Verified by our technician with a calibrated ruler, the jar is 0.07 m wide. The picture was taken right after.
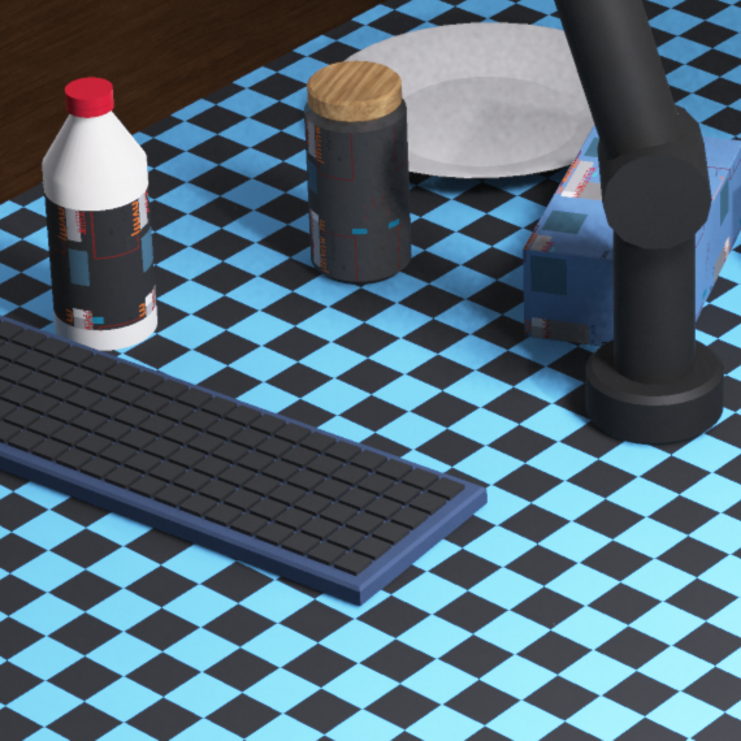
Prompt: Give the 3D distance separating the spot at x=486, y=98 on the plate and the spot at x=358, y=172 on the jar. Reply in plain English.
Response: Straight line: 0.3 m.

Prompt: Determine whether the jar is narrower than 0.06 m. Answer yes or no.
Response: No.

